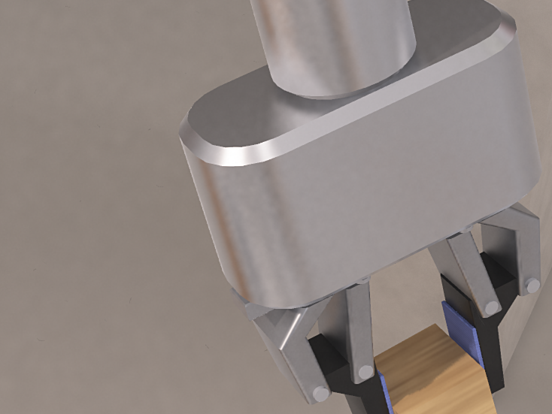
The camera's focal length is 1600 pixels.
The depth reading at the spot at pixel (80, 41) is 2270 mm.
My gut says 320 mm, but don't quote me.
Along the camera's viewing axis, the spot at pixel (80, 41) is 2270 mm out.
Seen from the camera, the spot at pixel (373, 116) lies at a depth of 421 mm.
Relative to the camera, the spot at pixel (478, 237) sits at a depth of 1638 mm.
